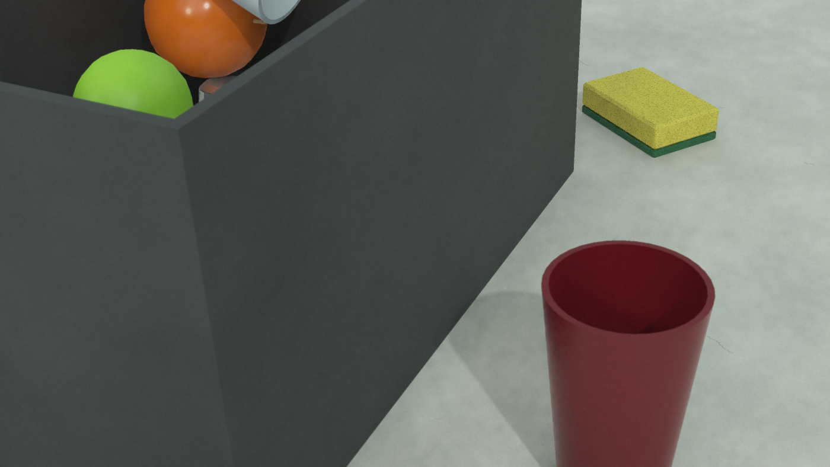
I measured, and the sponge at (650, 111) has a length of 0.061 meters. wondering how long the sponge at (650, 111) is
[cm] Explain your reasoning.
Physical size ≈ 6.1 cm (as stated)
Answer: 6.1 cm
